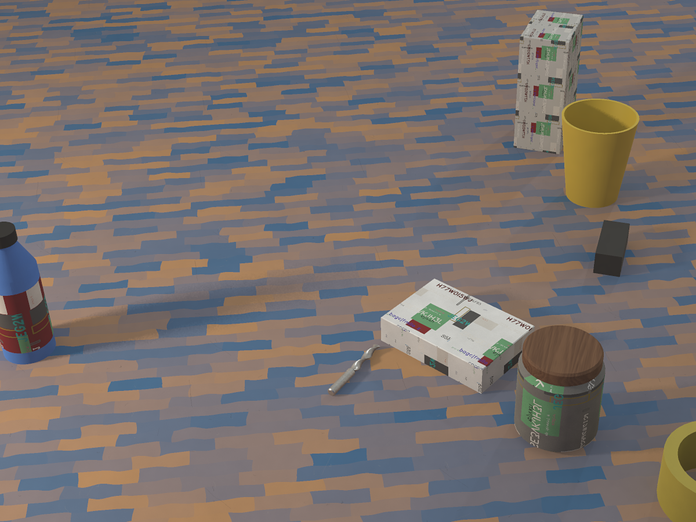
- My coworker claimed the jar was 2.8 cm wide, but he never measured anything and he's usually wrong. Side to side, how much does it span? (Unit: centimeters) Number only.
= 7.6
